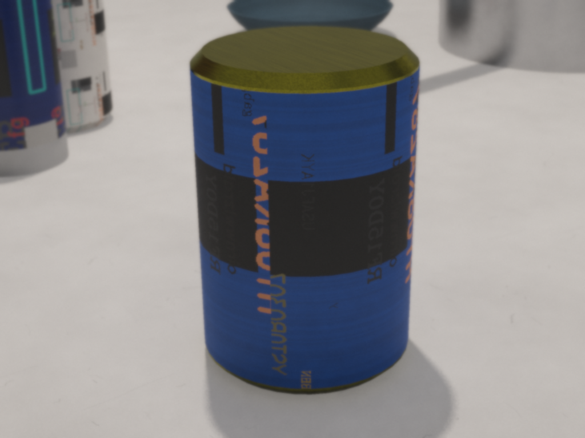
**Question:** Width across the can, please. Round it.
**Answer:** approx. 7 cm

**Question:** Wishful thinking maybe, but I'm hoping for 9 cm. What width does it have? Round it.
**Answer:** approx. 7 cm

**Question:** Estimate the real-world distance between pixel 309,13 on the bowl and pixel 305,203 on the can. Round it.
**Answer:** approx. 60 cm

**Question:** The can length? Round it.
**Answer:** approx. 13 cm

